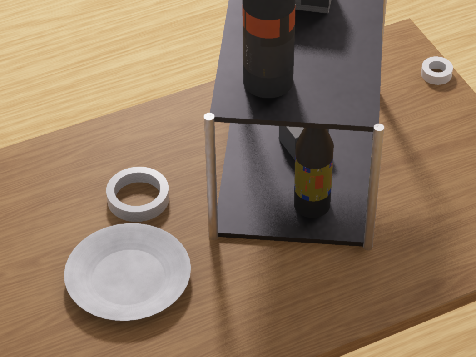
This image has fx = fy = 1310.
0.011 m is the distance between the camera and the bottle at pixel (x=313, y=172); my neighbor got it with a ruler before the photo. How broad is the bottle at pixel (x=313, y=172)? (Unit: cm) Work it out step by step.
0.011 m can't be right, so I'll go by the picture.
Distance from the camera ≈ 207.8 cm
Endpoints: (295, 172), (332, 173)
Size in pixels = √((332 − 295)² + (173 − 172)²) = 37 px
Physical size = distance from the camera × size in pixels ÷ focal length = 207.8 × 37 ÷ 1310 = 5.9 cm
